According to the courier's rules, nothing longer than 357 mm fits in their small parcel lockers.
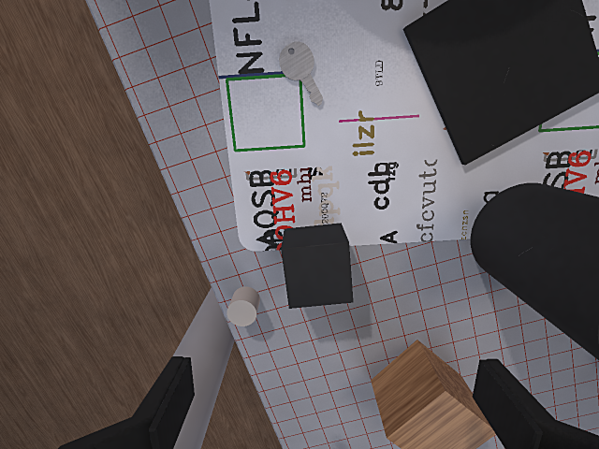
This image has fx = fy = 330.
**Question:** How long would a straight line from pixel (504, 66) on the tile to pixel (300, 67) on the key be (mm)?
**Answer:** 132 mm

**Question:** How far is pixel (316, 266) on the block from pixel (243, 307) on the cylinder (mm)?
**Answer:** 73 mm

